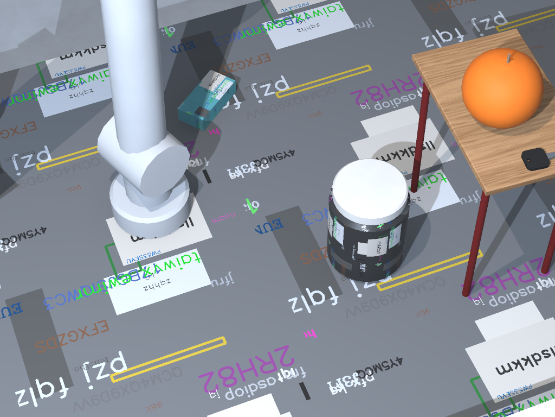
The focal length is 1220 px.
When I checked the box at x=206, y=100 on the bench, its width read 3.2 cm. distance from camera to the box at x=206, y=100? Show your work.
Real span = 3.2 cm, as given
Opposite edges: (194, 89), (220, 110)
Span in the image = √((220 - 194)² + (110 - 89)²) = 33 px
Distance from the camera = focal length × real span / span in the image = 1220 × 3.2 / 33 = 118.3 cm
